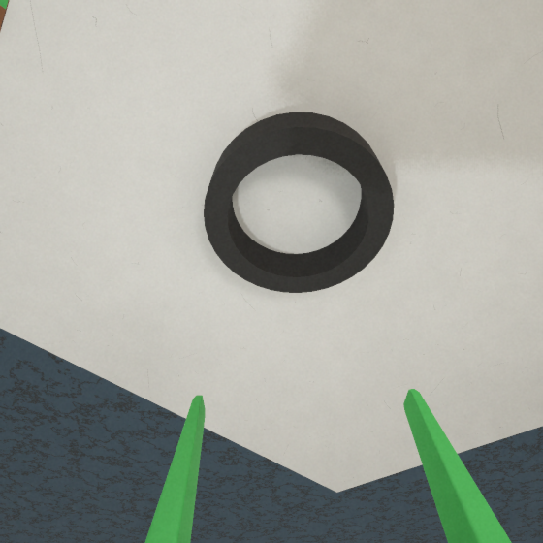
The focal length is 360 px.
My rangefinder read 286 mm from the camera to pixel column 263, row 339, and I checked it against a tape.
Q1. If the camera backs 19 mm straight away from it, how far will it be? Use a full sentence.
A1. That comes to 305 mm.

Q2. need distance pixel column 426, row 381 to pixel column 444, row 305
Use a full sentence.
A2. Measured point to point, pixel column 426, row 381 and pixel column 444, row 305 are 93 mm apart.

